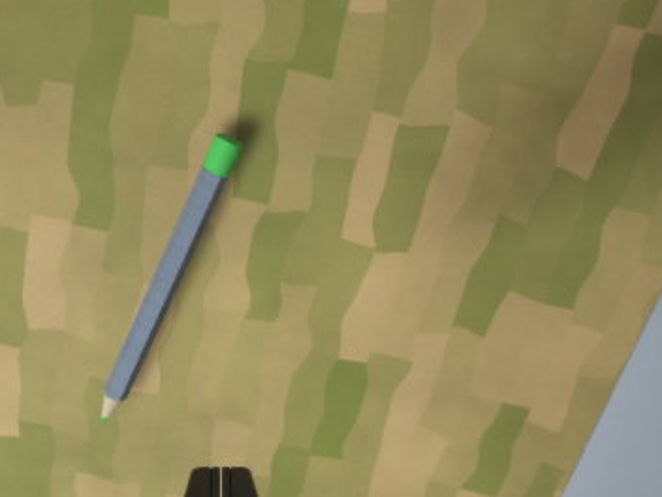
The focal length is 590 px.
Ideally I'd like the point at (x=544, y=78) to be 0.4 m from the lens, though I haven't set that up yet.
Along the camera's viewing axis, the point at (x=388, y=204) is 0.227 m out.
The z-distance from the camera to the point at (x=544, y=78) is 0.222 m.
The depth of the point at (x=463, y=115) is 0.222 m.
